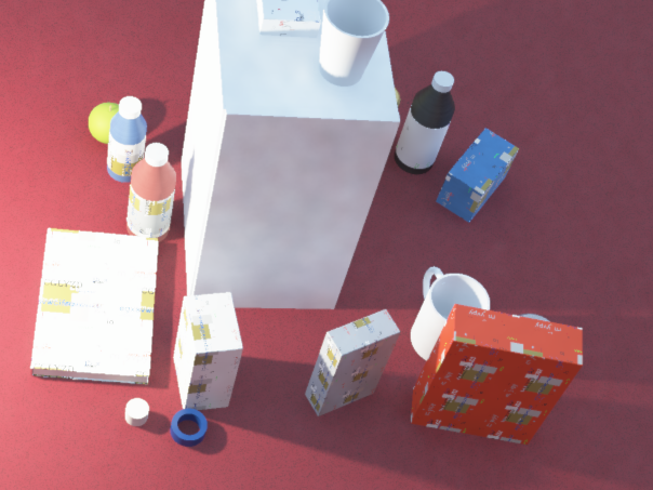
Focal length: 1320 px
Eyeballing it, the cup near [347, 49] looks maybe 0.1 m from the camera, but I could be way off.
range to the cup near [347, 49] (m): 1.5
